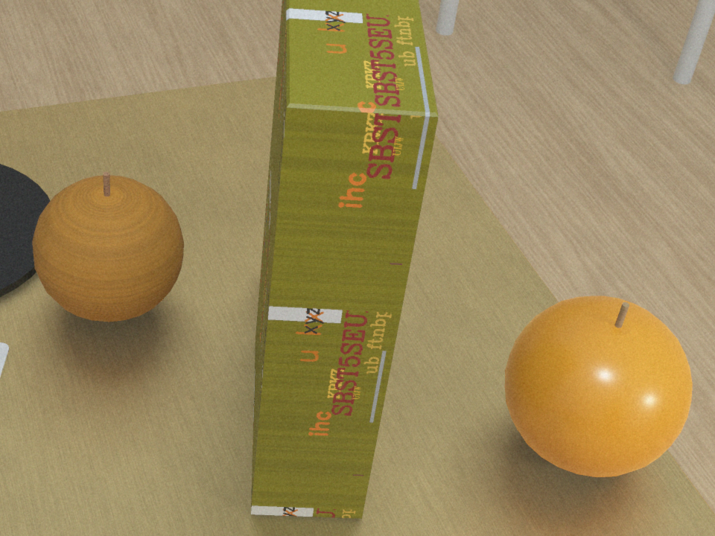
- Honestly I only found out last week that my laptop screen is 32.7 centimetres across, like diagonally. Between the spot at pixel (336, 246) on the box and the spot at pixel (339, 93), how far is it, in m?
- 0.047 m.
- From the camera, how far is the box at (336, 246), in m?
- 0.335 m.
